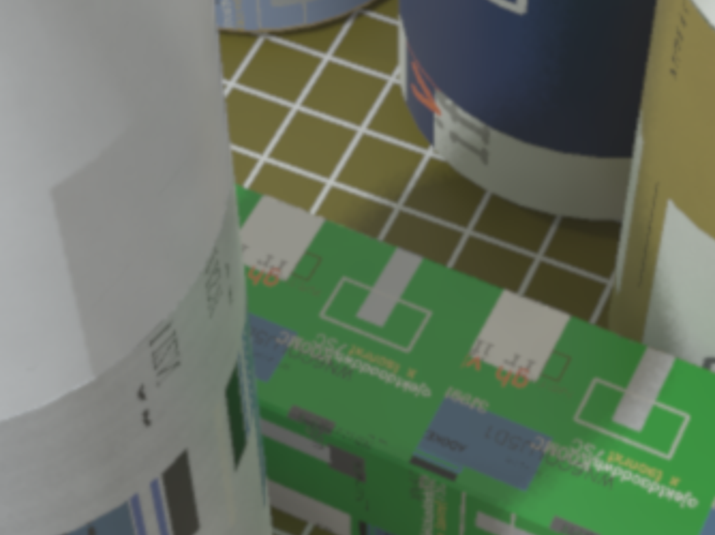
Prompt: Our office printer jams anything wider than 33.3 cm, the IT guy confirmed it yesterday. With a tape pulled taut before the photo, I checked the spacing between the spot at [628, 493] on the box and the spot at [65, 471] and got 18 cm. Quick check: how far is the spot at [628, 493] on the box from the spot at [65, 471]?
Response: 18 cm

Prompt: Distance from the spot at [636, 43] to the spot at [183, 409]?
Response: Roughly 21.2 cm

